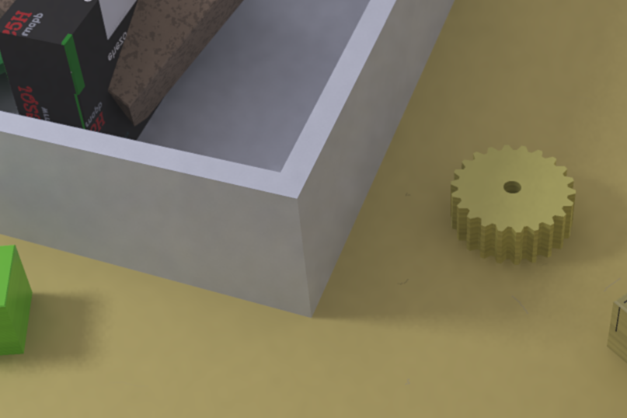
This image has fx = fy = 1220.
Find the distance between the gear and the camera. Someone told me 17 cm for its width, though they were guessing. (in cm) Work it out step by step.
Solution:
True span ~ 5.1 cm
Edges: (451, 205), (573, 205)
Apparent span = 573 - 451 = 122 px
Distance from the camera = focal length * true span / apparent span = 1220 * 5.1 / 122 = 51.0 cm
